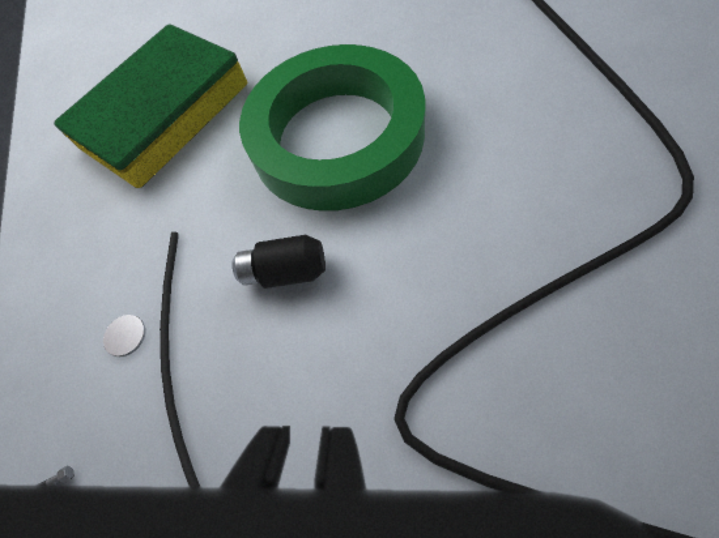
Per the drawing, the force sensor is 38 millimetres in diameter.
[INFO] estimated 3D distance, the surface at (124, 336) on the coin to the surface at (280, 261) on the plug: 100 millimetres
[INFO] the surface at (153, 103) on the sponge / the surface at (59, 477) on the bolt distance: 220 millimetres
